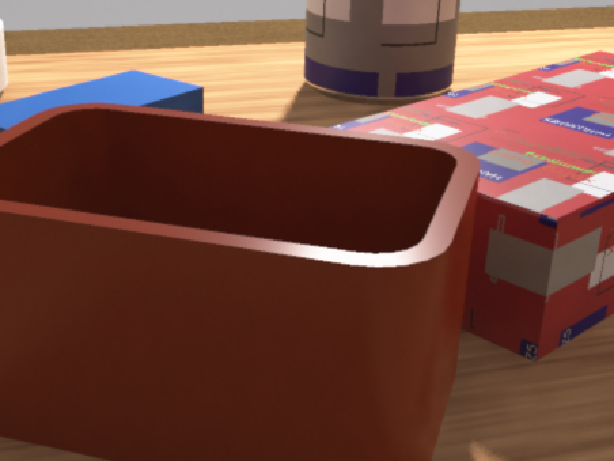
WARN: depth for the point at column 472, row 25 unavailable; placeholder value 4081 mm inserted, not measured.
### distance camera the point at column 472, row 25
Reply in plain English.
The z-distance from the camera to the point at column 472, row 25 is 5096 mm.

